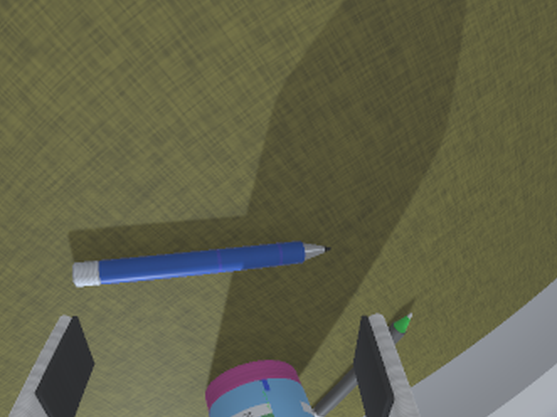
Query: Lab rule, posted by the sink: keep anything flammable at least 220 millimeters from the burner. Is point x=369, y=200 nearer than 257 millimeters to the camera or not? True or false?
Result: true
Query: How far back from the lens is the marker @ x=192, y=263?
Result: 180 millimeters
